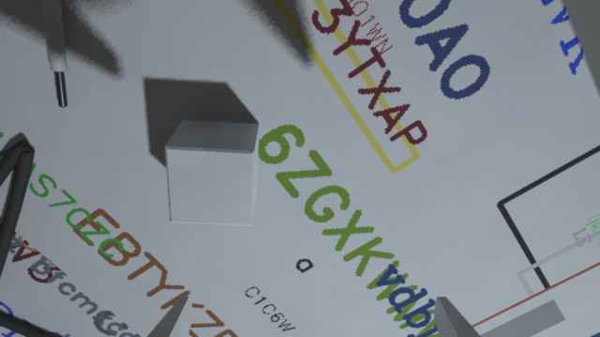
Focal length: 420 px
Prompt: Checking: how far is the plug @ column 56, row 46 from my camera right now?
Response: Around 19.1 cm.

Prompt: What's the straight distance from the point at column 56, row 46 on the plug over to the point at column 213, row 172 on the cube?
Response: Around 9.2 cm.

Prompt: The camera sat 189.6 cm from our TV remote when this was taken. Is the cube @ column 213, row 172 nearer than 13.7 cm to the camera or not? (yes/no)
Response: No.

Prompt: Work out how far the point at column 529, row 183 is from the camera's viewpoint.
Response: Around 23.6 cm.

